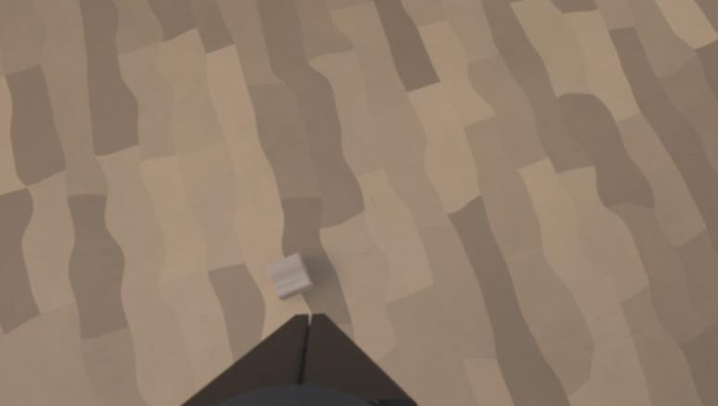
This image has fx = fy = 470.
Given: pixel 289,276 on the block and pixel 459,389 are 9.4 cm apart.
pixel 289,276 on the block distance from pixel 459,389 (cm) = 9.4
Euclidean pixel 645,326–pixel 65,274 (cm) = 28.1
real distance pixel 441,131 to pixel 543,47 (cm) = 7.9
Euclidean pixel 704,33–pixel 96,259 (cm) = 35.2
